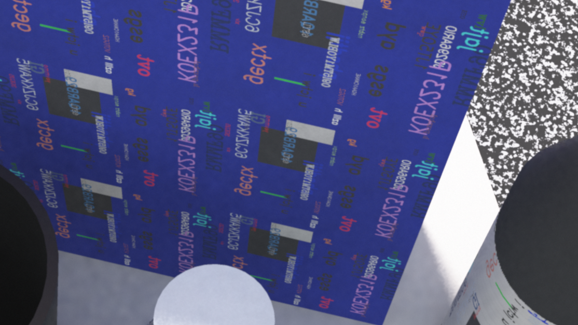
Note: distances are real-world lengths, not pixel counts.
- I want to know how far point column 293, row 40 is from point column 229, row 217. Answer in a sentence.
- A string stretched from point column 293, row 40 to point column 229, row 217 would measure 10.6 centimetres.
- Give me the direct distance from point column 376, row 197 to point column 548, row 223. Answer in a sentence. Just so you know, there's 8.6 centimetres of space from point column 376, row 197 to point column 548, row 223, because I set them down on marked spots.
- Measured in 3D, the distance from point column 376, row 197 to point column 548, row 223 is 8.6 centimetres.
